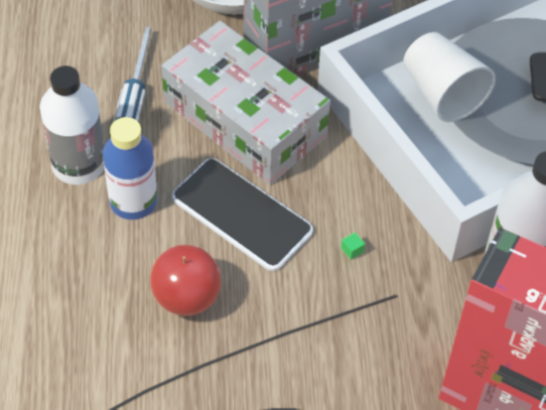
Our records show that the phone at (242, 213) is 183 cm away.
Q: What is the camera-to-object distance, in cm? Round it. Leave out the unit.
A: 183
